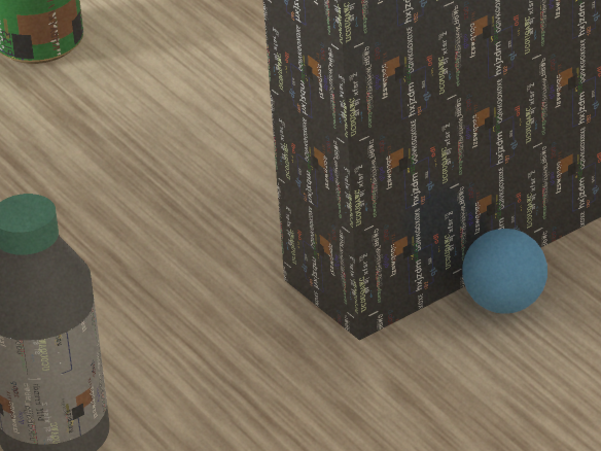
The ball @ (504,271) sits 1.5 meters from the camera.
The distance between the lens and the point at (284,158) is 1.5 meters.
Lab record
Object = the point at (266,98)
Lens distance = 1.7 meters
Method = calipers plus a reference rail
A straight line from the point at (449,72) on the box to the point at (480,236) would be 0.1 meters long.
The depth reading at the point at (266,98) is 1.7 meters.
